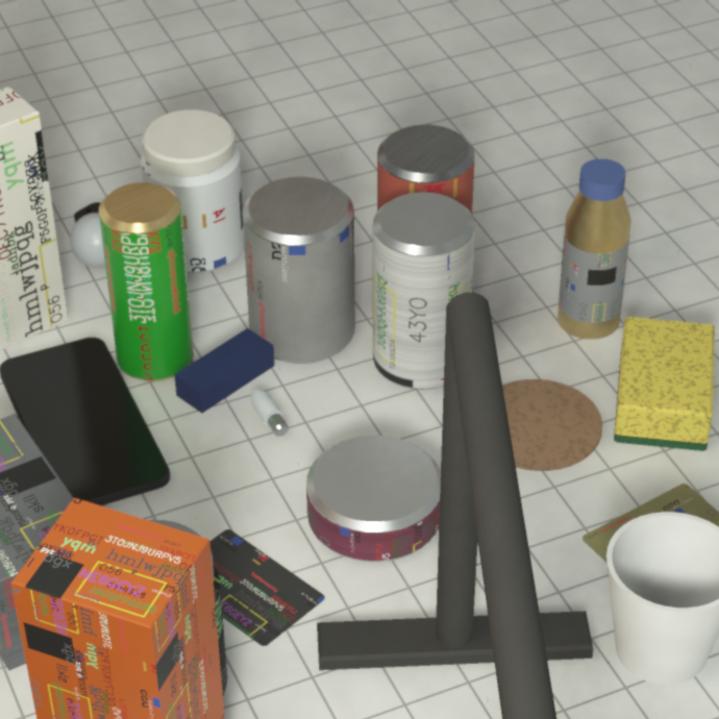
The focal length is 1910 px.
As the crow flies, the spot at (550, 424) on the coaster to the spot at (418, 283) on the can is 0.13 meters.
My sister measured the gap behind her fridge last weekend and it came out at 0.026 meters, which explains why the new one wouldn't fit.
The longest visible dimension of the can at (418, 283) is 0.13 meters.
